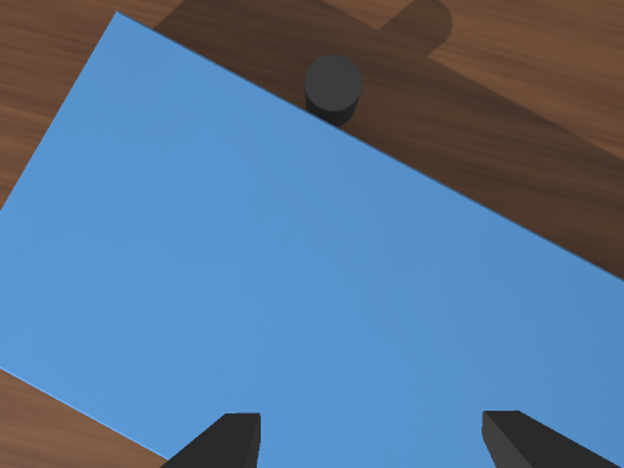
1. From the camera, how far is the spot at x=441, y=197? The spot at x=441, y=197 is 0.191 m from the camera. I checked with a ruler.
0.191 m
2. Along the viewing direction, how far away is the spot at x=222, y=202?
About 0.191 m
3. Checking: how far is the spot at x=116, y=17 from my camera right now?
About 0.194 m
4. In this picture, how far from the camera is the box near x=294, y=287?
About 0.189 m
